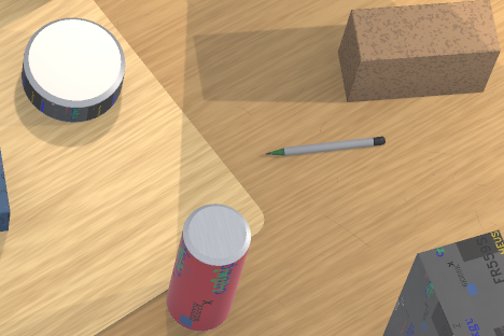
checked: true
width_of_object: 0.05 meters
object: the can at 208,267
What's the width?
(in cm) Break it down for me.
Actual size = 5.0 cm, as given
There's nothing to calculate: the width is 5.0 cm.
